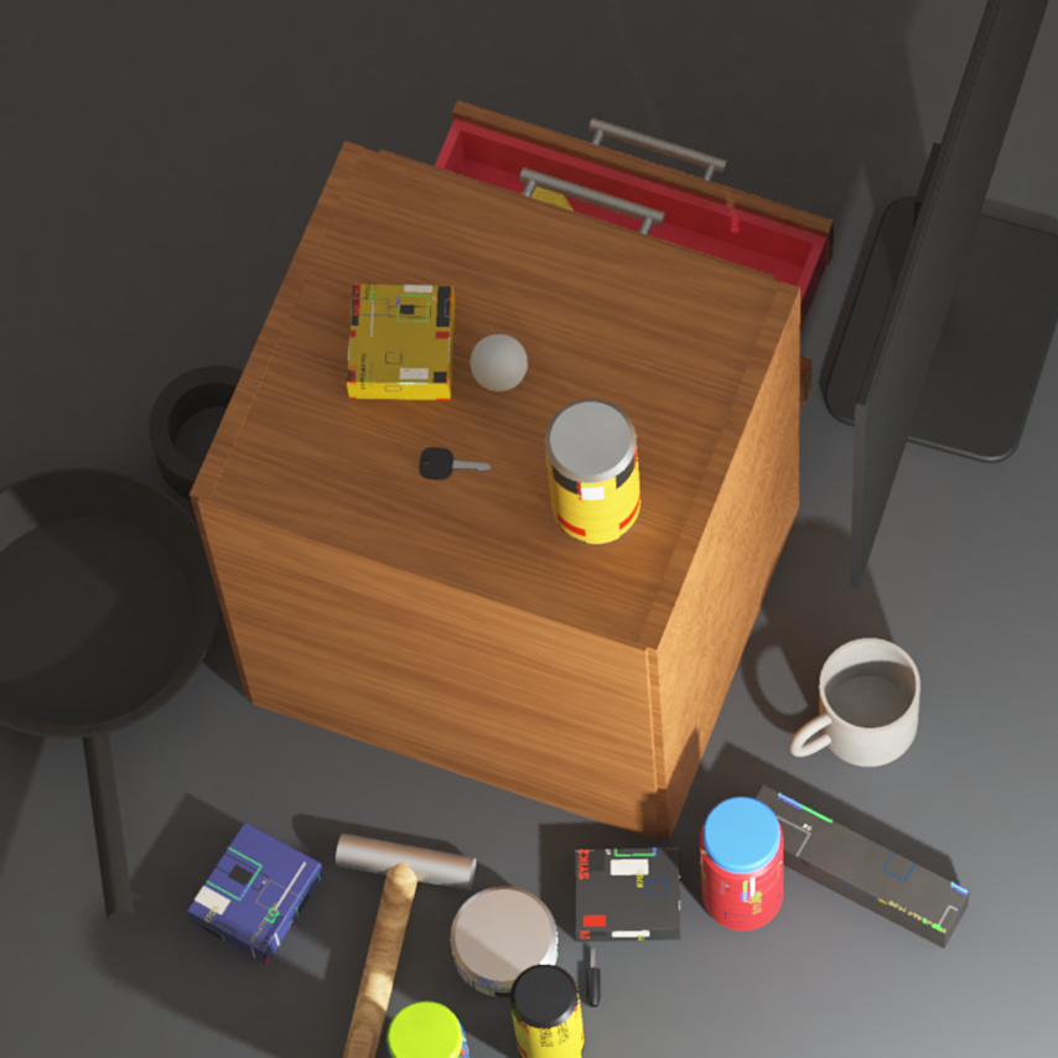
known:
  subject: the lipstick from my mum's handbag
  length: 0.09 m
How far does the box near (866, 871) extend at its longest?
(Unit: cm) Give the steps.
Distance from the camera ≈ 400.3 cm
Opposite edges: (781, 828), (959, 921)
Apparent size = √((959 - 781)² + (921 - 828)²) = 201 px
Focal length ≈ 4990 px
Physical size = distance from the camera × apparent size / focal length = 400.3 × 201 / 4990 = 16.1 cm
